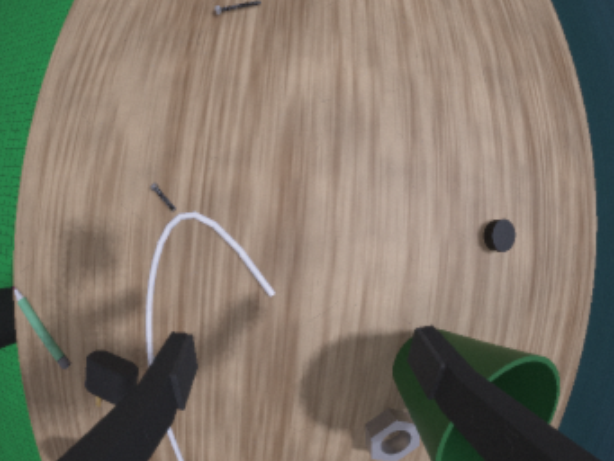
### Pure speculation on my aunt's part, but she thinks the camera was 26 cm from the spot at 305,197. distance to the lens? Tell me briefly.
Looks like 21.2 cm.

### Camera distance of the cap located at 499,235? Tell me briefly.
The depth is 21.3 cm.

